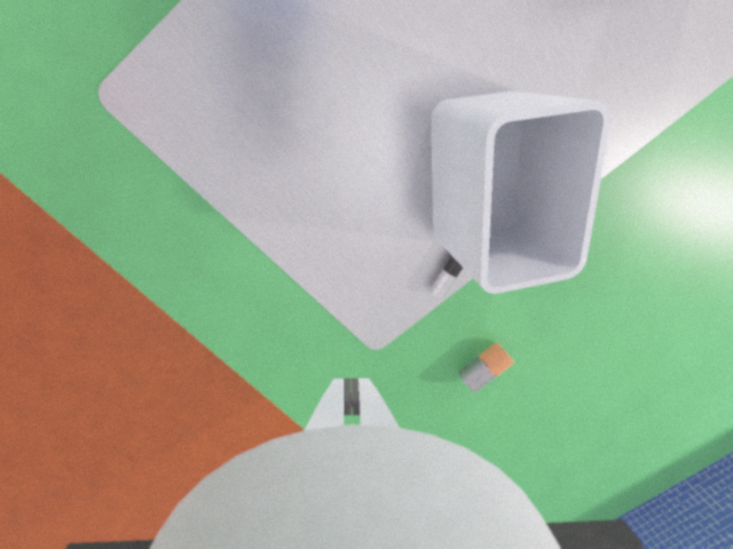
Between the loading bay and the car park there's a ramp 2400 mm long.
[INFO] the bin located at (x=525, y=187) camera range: 327 mm.
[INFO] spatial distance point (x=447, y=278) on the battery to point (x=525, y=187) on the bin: 97 mm.
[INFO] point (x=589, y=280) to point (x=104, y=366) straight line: 1265 mm.
